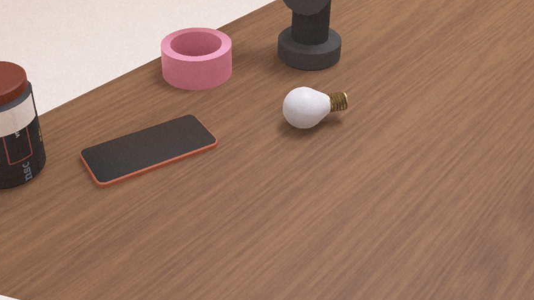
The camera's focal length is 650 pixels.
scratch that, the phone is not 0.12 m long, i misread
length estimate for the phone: 0.159 m.
